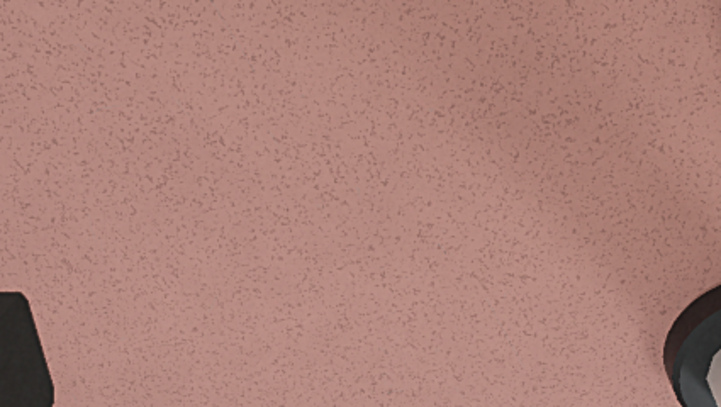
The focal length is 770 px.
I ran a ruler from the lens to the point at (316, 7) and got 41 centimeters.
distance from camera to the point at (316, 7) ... 41 centimeters
